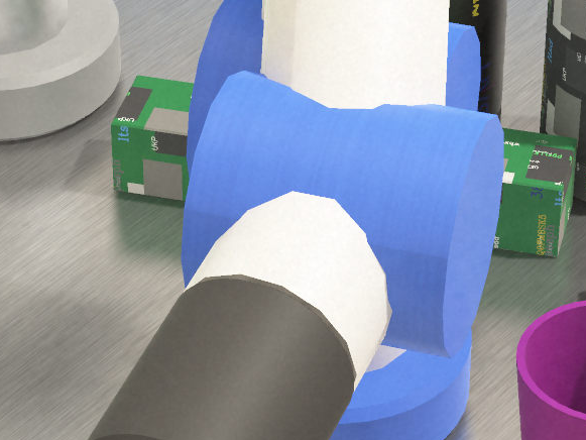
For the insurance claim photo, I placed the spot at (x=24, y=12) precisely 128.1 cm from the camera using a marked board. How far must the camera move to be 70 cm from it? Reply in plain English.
That would be 58.1 cm.

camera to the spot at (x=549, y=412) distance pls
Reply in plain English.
It's 98.2 cm away.

